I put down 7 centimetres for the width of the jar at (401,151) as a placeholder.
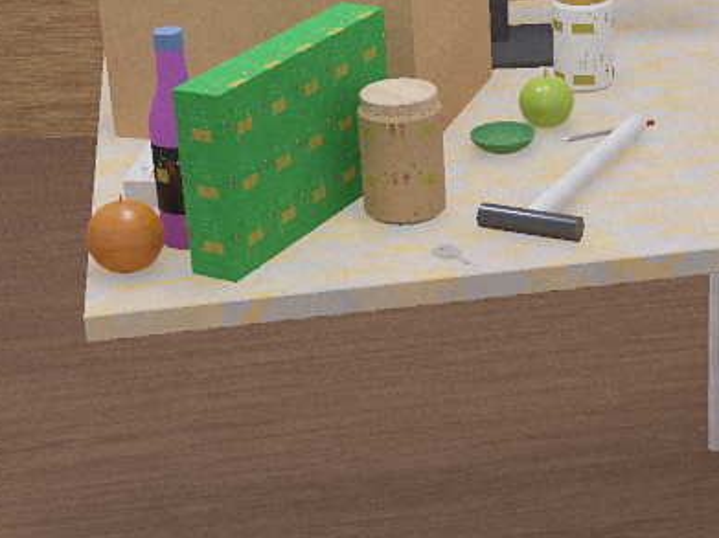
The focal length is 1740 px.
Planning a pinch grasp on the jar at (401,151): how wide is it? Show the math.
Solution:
Depth ≈ 183.5 cm
Opposite edges: (362, 154), (442, 149)
Apparent size = √((442 − 362)² + (154 − 149)²) = 80 px
Physical size = depth × apparent size ÷ focal length = 183.5 × 80 ÷ 1740 = 8.4 cm
